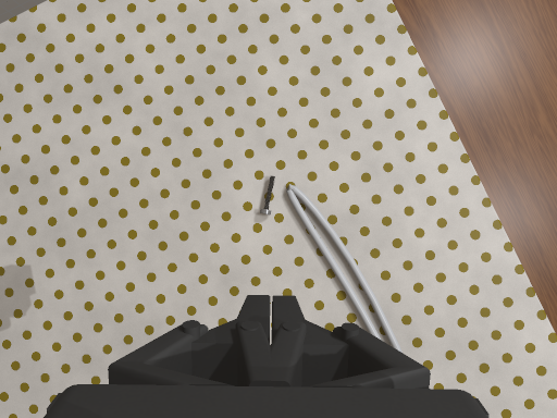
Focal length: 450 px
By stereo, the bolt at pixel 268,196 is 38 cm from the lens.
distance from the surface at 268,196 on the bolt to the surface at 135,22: 20 cm
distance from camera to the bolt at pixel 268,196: 38 cm
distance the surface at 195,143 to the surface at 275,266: 13 cm
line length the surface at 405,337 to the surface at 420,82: 22 cm
